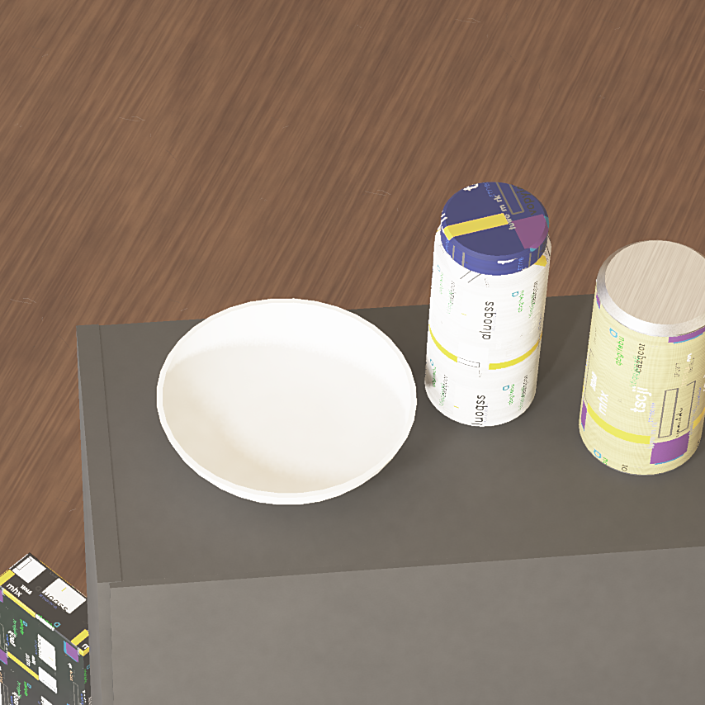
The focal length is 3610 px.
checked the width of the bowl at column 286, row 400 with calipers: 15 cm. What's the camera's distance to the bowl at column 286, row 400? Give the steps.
Real span ≈ 15.0 cm (from the question)
Opposite edges: (157, 401), (416, 401)
Span in the image = 416 - 157 = 259 px
Distance = focal length * real span / span in the image = 3610 * 15.0 / 259 = 209.1 cm
